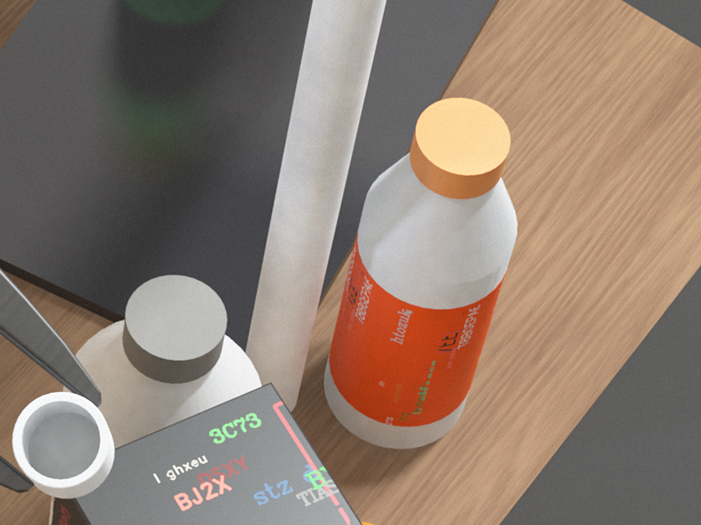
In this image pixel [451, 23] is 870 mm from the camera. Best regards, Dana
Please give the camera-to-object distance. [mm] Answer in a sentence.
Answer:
I'll go with the given 870 mm.
